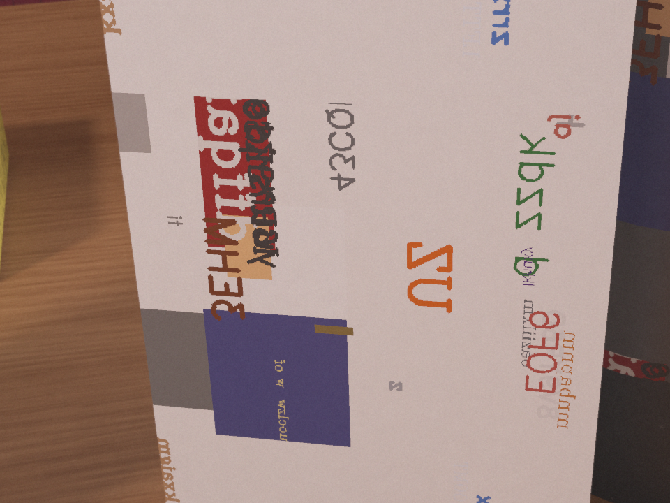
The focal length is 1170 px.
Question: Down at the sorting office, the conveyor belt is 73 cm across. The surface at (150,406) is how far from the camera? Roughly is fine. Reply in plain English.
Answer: The distance from the camera to the surface at (150,406) is 34 cm.

